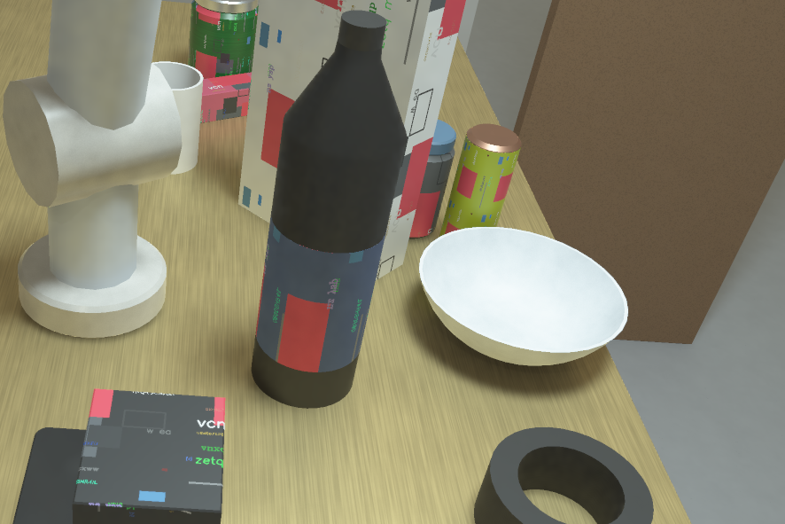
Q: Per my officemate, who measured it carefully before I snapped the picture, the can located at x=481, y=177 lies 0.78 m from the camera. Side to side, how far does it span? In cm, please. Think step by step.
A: Depth ≈ 78.0 cm (given)
Endpoints: (454, 177), (506, 191)
Apparent span = √((506 - 454)² + (191 - 177)²) = 54 px
Focal length ≈ 950 px
Real span = depth · apparent span / focal length = 78.0 · 54 / 950 = 4.4 cm
